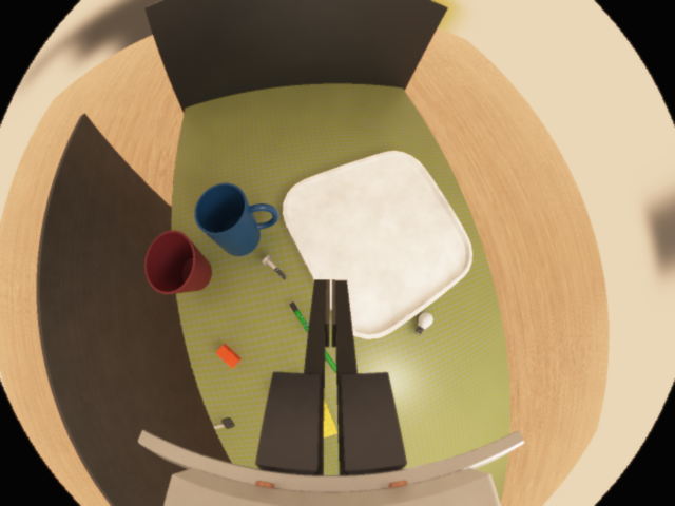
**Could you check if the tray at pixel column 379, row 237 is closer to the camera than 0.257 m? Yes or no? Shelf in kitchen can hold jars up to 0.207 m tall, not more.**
no

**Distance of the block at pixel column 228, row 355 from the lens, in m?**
Maybe 0.288 m.

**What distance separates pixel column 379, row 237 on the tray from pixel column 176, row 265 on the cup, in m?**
About 0.348 m.

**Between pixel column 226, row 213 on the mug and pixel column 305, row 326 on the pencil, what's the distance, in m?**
About 0.216 m, straight-line.

